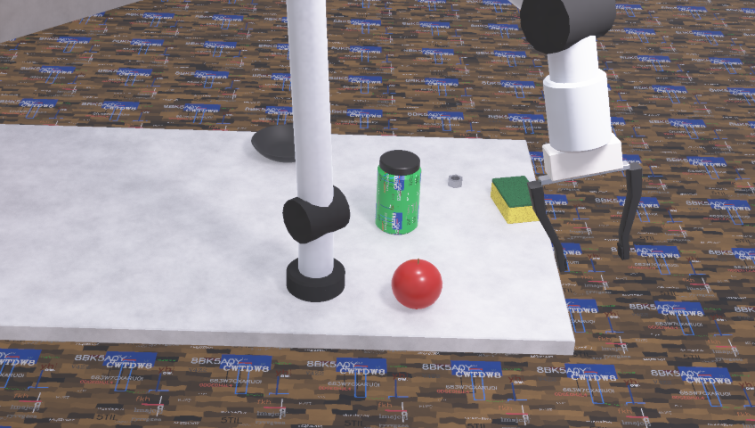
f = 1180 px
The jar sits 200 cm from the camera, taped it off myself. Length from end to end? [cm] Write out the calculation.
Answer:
Distance from the camera ≈ 200.0 cm (from the question)
Opposite edges: (396, 234), (400, 150)
Size in pixels = √((400 − 396)² + (234 − 150)²) = 84 px
True size = distance from the camera × size in pixels / focal length = 200.0 × 84 / 1180 = 14.2 cm
